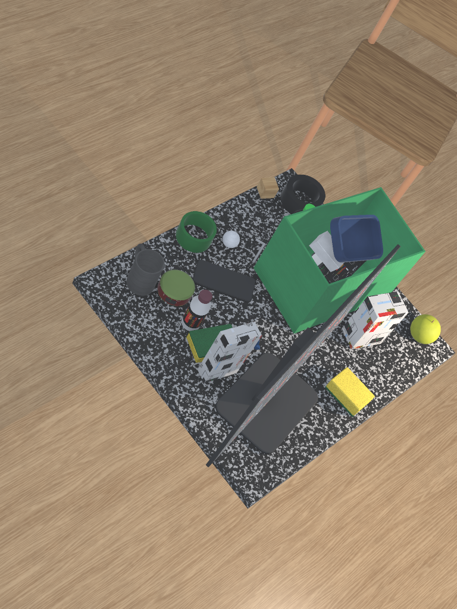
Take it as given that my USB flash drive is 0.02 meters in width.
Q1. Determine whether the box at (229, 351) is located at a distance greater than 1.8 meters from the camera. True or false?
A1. True

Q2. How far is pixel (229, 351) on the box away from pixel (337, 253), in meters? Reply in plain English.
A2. I'd say 0.4 meters.

